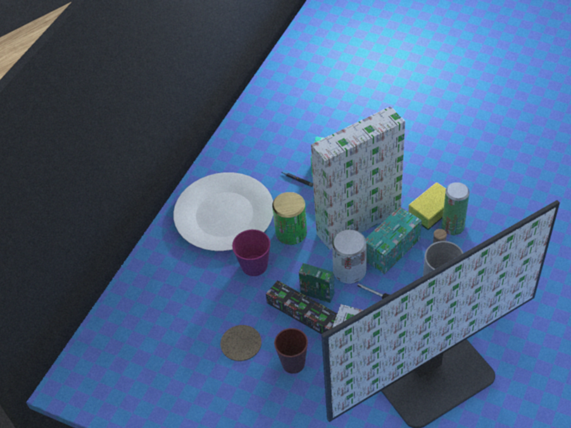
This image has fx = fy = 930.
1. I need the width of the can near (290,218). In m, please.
0.07 meters
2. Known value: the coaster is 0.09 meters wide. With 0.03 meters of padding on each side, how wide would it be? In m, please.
0.15 meters
